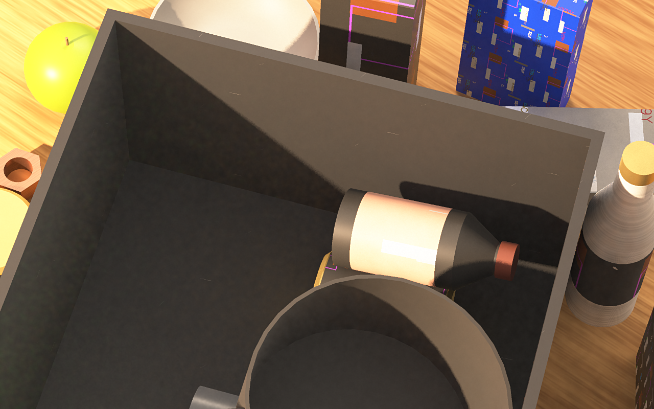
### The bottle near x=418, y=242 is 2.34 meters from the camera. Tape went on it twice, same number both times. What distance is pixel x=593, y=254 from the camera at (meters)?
~2.38 meters

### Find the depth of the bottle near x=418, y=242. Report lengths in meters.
2.34 meters

